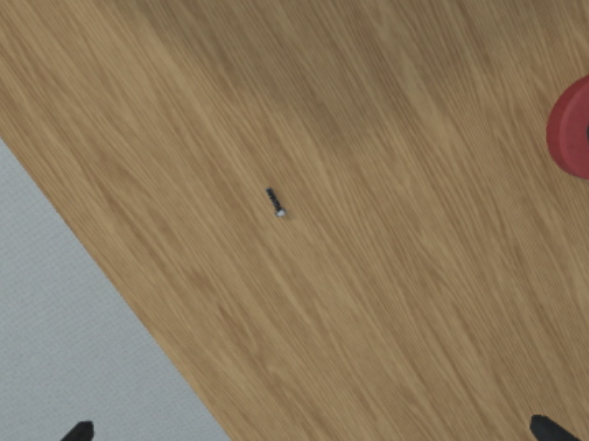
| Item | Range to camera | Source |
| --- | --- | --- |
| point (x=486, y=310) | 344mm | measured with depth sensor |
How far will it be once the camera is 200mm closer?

144mm

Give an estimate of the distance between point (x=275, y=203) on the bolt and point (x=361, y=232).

65mm

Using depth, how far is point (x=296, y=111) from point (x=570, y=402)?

313mm

